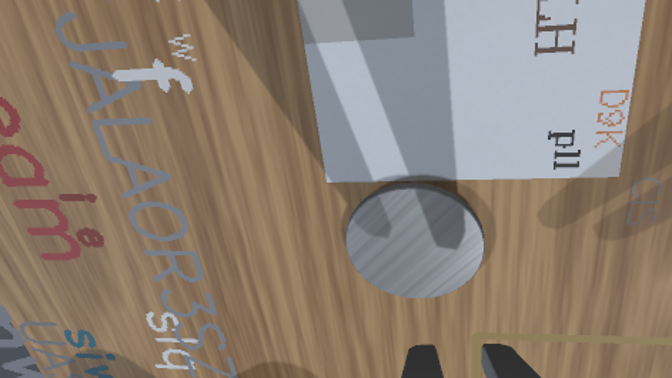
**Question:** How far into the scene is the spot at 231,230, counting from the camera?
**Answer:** ~4.6 inches.

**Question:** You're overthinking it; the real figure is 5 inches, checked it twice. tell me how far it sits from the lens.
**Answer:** 5 inches.

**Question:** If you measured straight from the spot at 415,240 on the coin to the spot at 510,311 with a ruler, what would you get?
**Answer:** ~1.1 inches.

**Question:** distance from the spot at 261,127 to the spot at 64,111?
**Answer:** ~1.6 inches.

